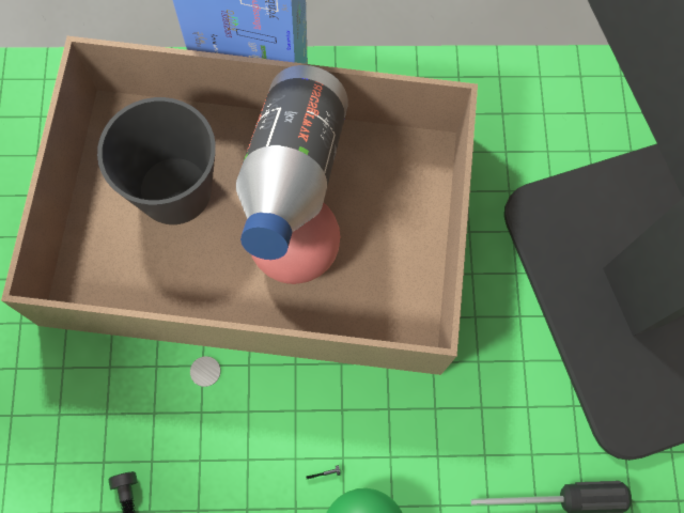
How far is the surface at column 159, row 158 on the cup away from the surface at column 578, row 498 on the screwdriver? Approximately 395 millimeters.
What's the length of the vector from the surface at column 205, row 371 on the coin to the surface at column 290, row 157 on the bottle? About 180 millimeters.
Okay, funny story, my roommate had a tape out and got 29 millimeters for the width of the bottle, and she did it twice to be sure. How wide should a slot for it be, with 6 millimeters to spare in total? It works out to 35 millimeters.
